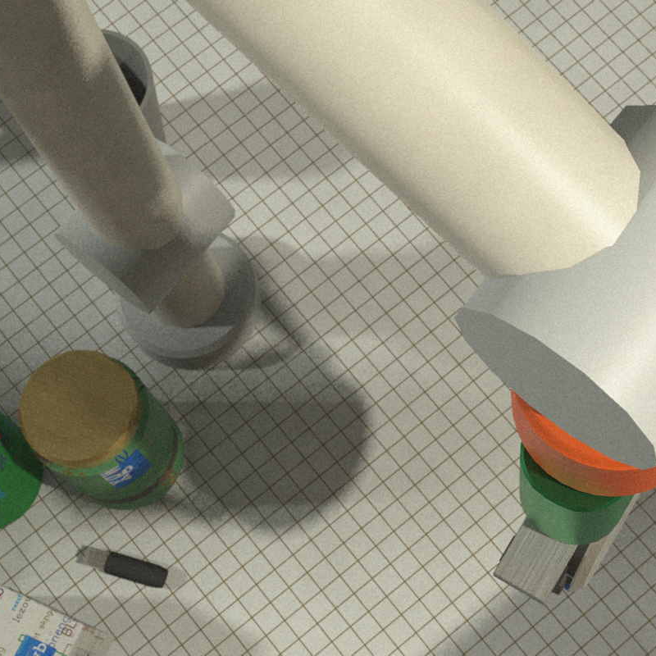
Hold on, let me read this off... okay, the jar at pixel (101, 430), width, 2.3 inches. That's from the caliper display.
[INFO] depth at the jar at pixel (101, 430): 27.6 inches
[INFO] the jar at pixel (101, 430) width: 2.3 inches
